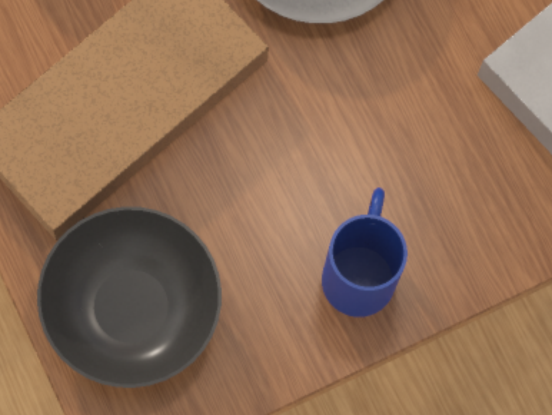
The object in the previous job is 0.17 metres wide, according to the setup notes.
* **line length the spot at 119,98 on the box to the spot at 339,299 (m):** 0.27
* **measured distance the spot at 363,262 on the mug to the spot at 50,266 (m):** 0.28
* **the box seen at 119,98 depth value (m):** 1.75
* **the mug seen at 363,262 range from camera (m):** 1.76
